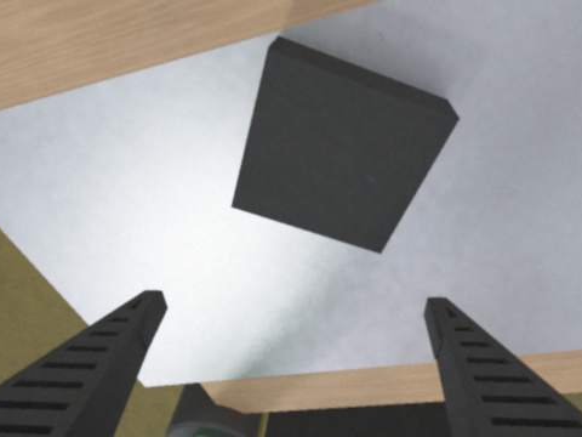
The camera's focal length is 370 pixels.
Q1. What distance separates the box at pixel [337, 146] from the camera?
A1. About 0.164 m.

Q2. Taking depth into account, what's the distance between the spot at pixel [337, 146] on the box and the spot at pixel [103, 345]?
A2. About 0.115 m.

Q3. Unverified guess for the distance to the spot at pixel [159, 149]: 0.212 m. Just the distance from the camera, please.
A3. About 0.208 m.

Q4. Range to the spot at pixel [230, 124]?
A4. About 0.194 m.

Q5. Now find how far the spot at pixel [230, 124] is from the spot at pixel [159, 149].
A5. About 0.045 m.

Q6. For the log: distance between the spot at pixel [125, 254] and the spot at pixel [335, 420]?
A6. About 1.341 m.

